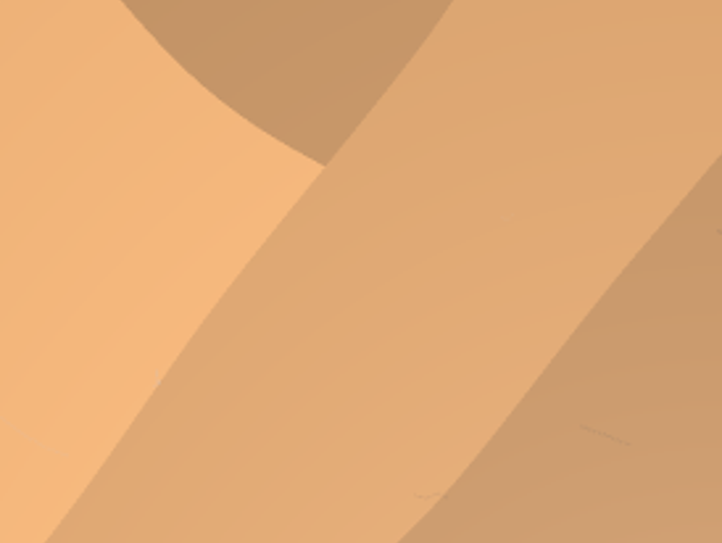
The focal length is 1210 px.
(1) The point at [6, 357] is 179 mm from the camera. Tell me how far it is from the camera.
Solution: 179 mm
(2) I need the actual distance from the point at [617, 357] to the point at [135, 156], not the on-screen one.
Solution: 72 mm
